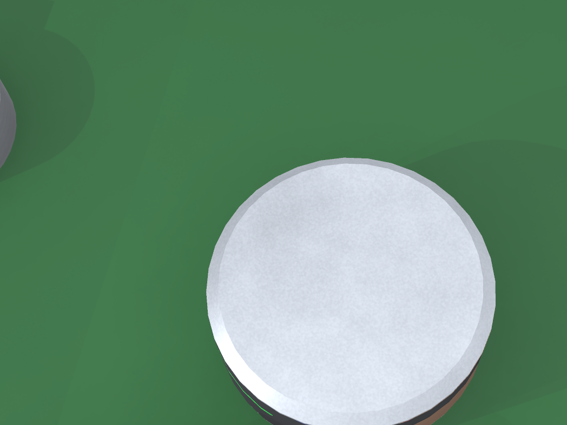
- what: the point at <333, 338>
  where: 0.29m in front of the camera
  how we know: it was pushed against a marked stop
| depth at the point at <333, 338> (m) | 0.29 |
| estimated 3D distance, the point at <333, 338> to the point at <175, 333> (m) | 0.06 |
